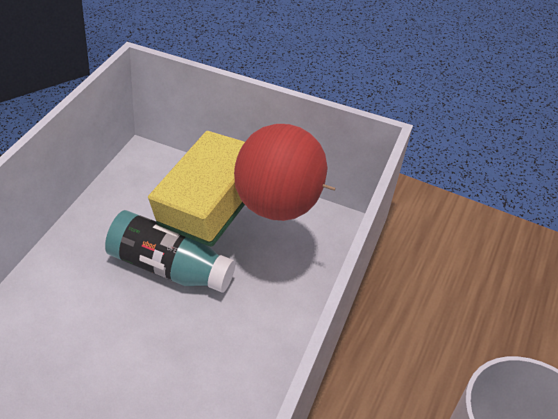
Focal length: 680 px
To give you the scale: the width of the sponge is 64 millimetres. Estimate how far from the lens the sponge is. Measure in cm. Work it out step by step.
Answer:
Real size: about 6.4 cm (given)
Endpoints: (176, 164), (238, 212)
Apparent size = sqrt((238 - 176)^2 + (212 - 164)^2) = 78 px
Distance from the camera = focal length * real size / apparent size = 680 * 6.4 / 78 = 55.8 cm
